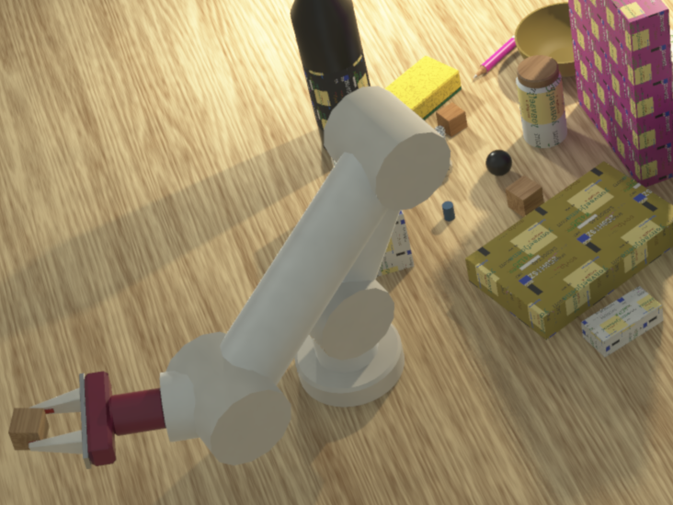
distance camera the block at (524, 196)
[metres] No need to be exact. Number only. 2.2
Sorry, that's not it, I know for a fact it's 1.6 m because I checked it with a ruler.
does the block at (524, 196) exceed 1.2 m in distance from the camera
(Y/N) Y
